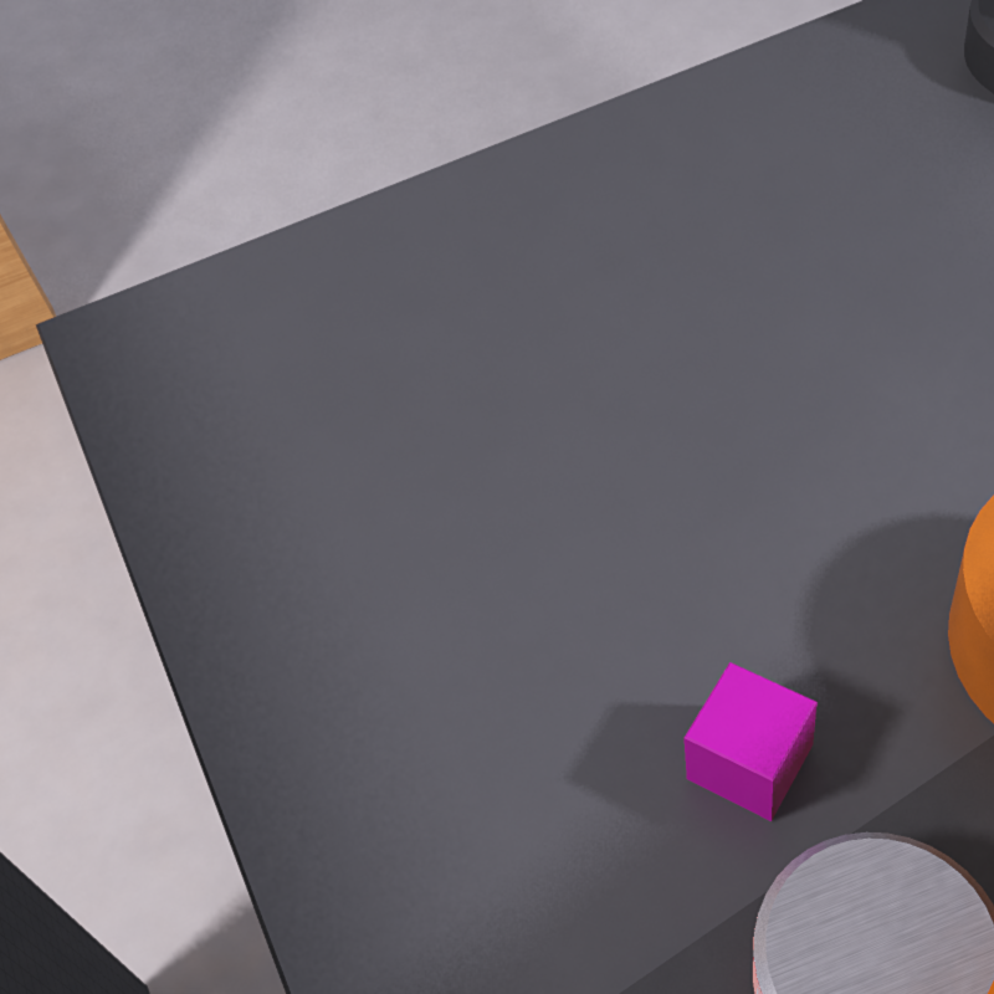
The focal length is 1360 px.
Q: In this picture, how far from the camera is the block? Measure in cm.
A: 50.2
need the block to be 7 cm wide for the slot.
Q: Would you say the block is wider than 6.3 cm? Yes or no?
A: No
